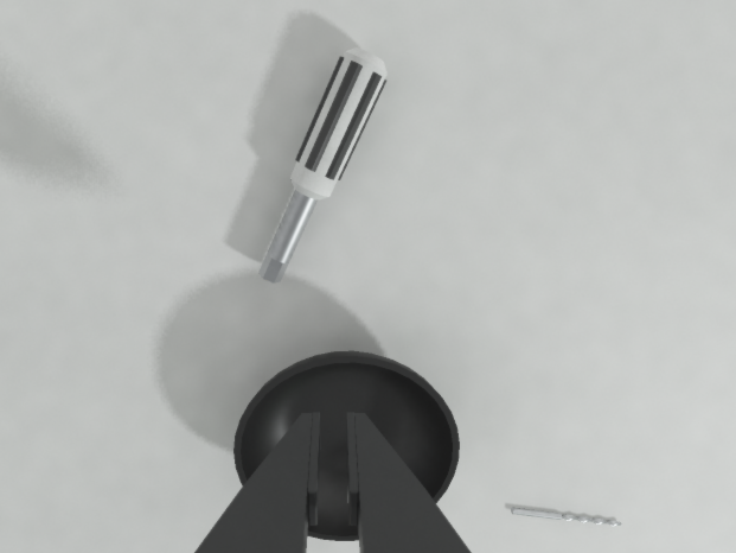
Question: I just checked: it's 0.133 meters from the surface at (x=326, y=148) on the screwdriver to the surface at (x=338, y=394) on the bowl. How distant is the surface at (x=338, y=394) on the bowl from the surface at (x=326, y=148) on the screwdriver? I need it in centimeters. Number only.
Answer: 13.3

